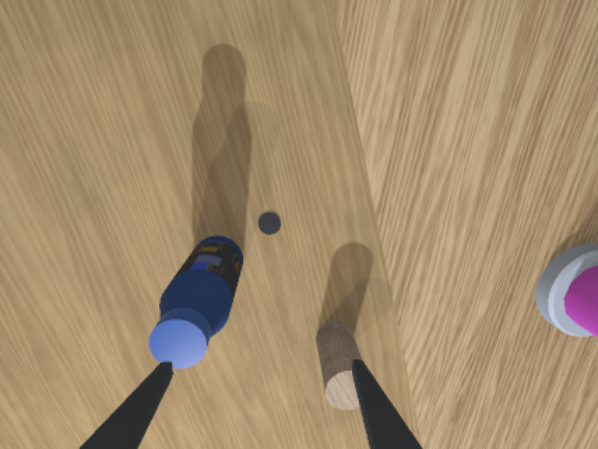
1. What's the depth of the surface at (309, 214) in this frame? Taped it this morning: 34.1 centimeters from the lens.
The answer is 34.1 centimeters.
